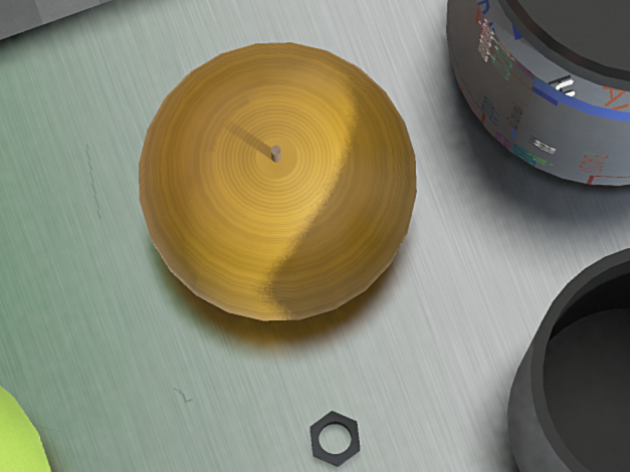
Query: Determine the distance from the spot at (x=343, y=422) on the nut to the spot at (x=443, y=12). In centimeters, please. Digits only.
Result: 11.8
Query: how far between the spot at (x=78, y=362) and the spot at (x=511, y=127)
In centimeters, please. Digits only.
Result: 13.4
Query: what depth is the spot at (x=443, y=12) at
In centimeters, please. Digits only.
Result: 91.7
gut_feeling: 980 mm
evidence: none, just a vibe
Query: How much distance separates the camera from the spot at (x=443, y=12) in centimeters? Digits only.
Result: 91.7
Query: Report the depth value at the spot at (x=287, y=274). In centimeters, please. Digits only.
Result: 84.8
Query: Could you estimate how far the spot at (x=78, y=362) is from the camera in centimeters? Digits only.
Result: 90.1
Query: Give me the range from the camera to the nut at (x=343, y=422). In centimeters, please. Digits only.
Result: 89.1
